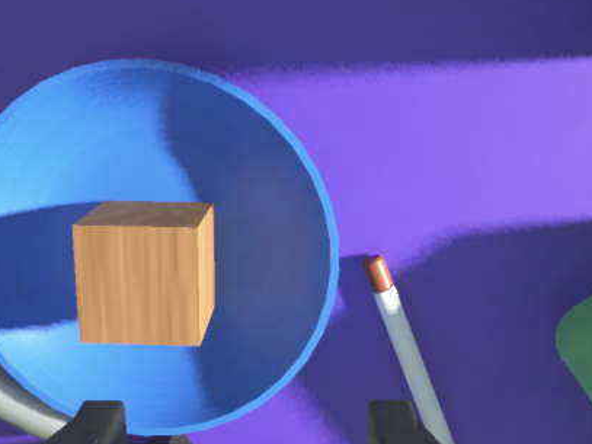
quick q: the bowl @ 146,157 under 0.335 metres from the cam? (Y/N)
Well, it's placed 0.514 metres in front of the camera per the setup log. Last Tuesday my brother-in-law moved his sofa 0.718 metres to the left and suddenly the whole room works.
N

